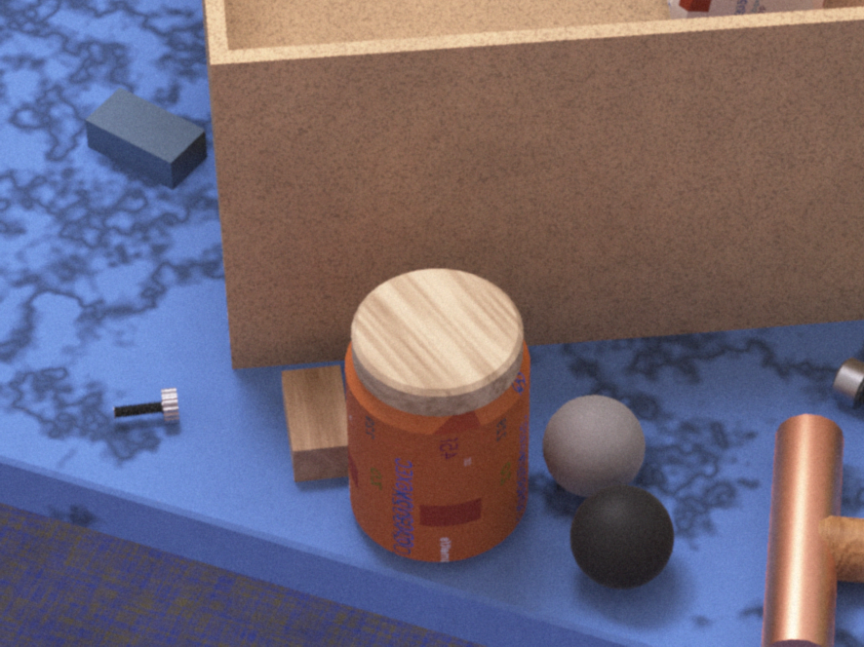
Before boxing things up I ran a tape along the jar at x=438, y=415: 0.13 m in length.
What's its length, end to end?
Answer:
0.13 m
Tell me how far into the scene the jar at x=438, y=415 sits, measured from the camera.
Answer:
1.58 m
